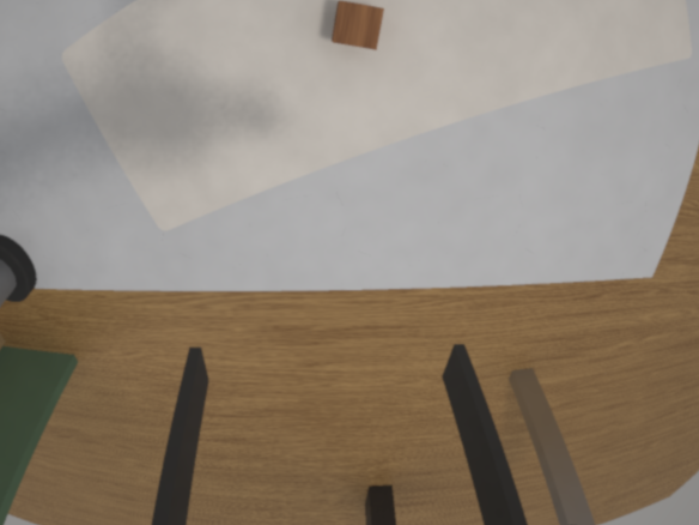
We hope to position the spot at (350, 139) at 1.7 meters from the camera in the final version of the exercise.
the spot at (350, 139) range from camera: 0.331 meters
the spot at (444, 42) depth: 0.288 meters
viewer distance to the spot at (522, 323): 1.404 meters
